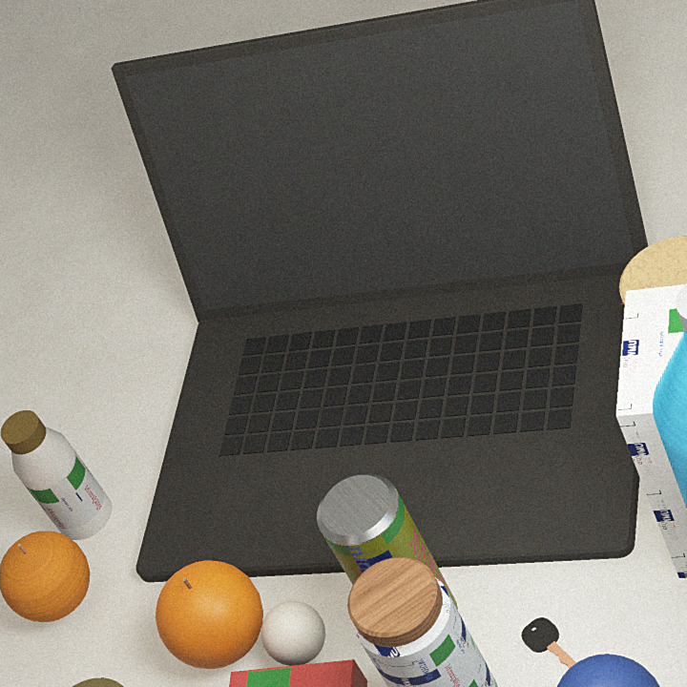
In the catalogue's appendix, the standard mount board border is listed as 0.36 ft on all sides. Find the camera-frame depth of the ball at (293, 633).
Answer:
4.2 ft
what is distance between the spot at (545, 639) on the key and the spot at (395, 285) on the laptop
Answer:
1.1 ft
